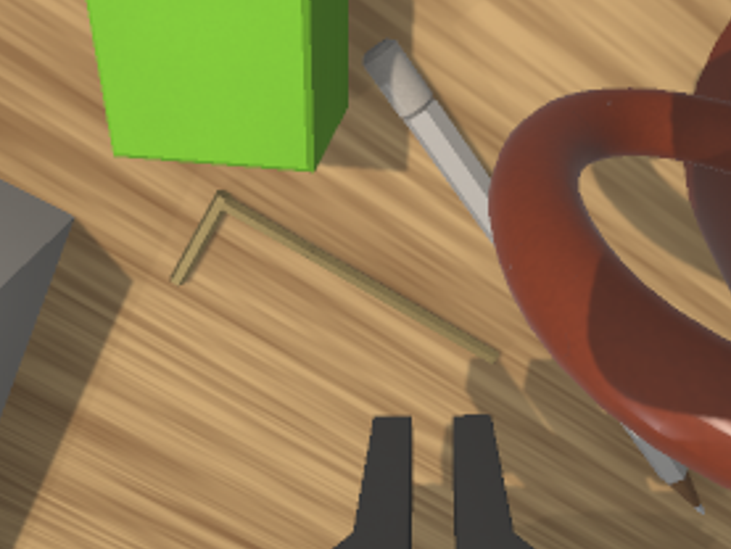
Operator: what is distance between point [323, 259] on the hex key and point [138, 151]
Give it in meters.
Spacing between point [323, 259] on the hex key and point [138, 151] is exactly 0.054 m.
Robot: 0.054 m
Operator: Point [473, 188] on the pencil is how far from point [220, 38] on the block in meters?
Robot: 0.059 m
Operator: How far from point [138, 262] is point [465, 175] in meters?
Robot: 0.082 m
